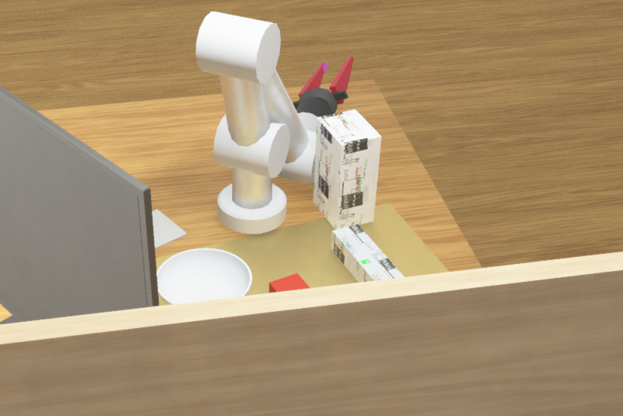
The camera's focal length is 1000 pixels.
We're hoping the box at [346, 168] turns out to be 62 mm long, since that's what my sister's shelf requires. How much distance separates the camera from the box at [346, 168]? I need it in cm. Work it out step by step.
True size ≈ 18.1 cm
Edge pixels: (344, 226), (349, 110)
Size in pixels = √((349 − 344)² + (226 − 110)²) = 116 px
Distance = focal length × true size / size in pixels = 1000 × 18.1 / 116 = 156.0 cm
